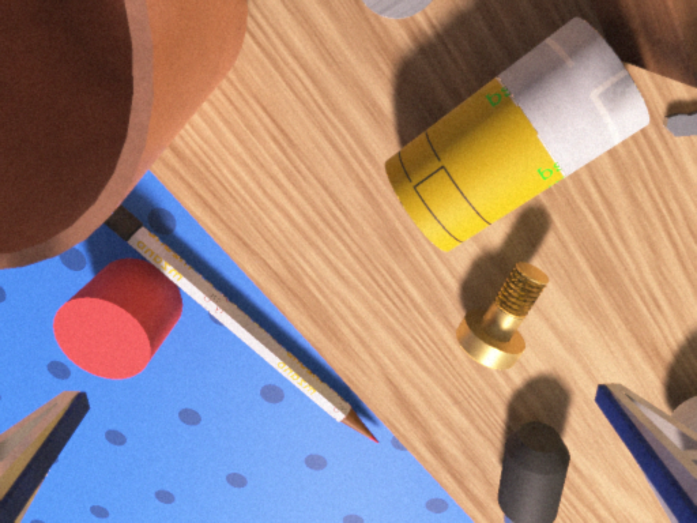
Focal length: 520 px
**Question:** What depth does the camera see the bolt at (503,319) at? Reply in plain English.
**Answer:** The z-distance from the camera to the bolt at (503,319) is 6.7 inches.

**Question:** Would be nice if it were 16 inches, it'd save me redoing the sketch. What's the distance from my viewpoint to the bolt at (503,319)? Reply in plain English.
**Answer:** The depth of the bolt at (503,319) is 6.7 inches.

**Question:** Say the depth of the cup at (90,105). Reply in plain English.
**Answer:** The z-distance from the camera to the cup at (90,105) is 5.8 inches.

